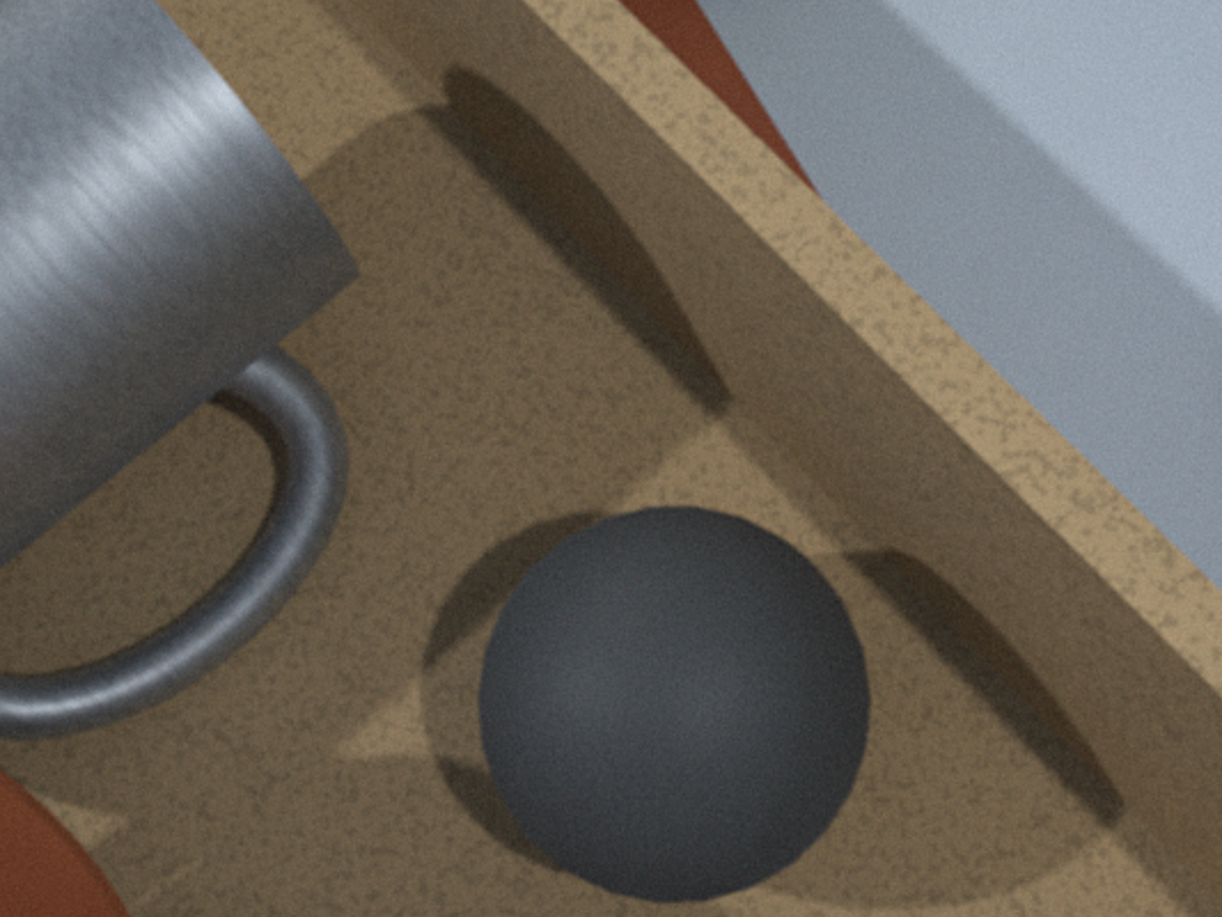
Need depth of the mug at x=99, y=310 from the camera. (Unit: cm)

19

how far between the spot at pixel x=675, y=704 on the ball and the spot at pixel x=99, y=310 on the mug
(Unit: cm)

9

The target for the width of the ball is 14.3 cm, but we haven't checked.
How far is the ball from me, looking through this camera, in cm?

18.6

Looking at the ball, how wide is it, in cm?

5.4

